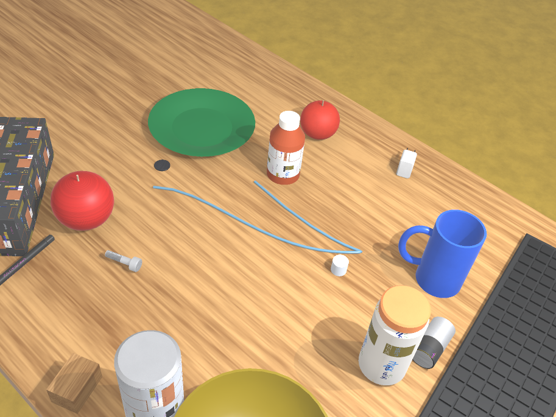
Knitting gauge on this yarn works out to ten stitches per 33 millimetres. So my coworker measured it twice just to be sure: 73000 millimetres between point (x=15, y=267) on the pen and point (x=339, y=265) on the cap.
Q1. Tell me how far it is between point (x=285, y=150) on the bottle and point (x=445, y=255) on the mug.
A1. Approximately 282 millimetres.

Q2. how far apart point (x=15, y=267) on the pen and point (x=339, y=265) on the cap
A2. I think there's been a mix-up: it looks like 428 millimetres, not 73000 millimetres.

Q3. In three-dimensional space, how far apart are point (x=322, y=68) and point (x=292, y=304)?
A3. Approximately 1579 millimetres.

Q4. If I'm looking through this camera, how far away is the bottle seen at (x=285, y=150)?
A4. Approximately 931 millimetres.

